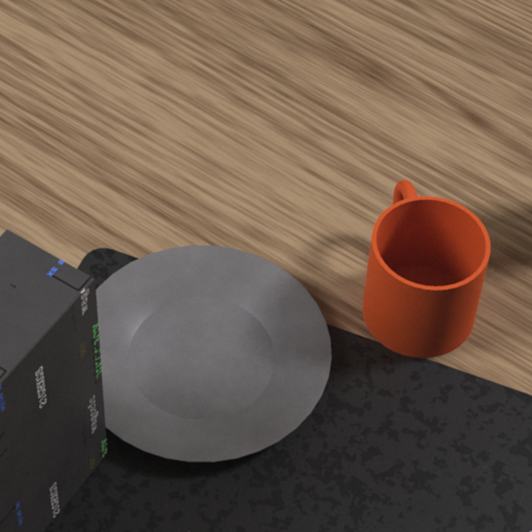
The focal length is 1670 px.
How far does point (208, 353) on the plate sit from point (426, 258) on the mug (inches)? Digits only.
6.9
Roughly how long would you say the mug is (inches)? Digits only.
4.4
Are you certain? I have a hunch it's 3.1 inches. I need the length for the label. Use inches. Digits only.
4.4
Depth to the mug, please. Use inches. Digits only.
47.2
